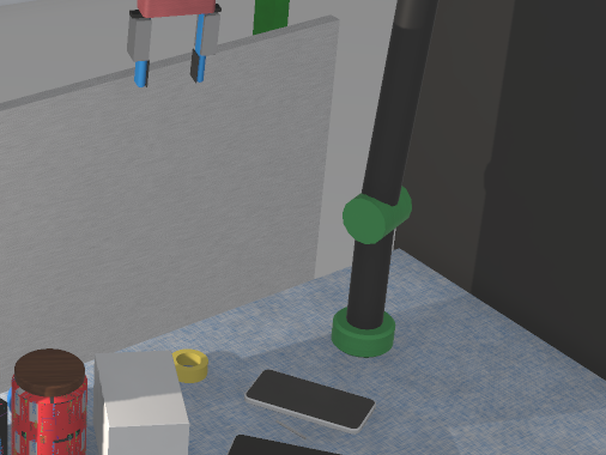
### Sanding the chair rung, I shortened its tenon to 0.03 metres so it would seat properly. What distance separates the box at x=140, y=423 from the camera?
about 2.11 metres

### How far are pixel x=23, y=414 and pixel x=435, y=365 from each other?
about 0.58 metres

